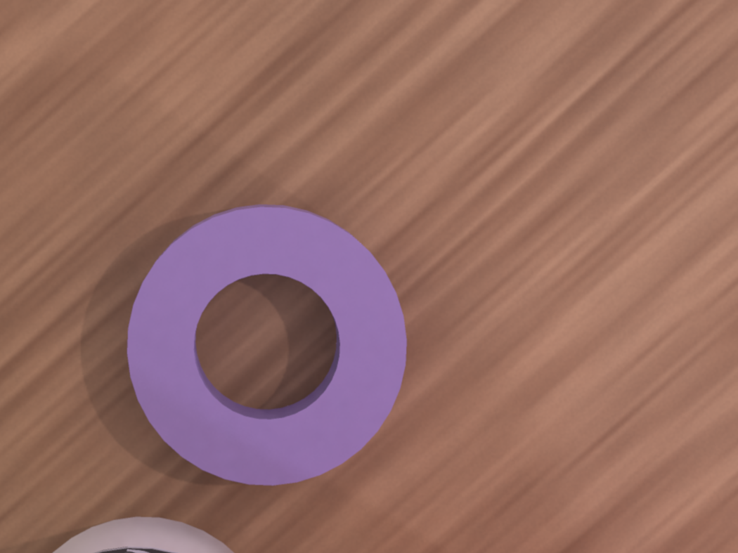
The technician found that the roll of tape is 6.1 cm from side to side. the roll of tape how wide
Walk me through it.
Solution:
True span ≈ 6.1 cm (given)
Answer: 6.1 cm
